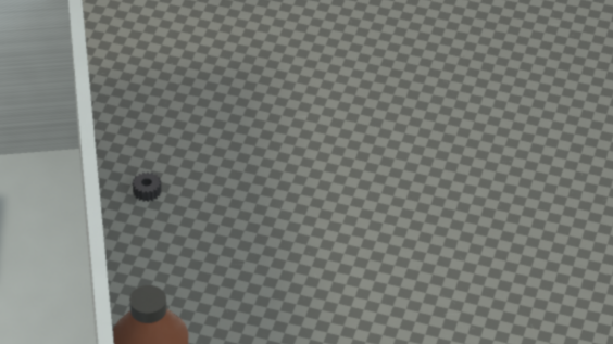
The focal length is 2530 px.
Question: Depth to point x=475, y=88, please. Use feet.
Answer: About 8 ft.

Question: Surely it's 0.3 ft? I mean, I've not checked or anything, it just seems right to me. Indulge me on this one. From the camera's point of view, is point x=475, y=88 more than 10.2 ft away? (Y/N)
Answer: N.

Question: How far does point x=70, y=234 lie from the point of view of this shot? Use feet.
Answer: About 7.6 ft.

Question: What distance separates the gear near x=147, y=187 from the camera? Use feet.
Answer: About 7.7 ft.

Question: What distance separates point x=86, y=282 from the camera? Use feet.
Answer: About 7.4 ft.

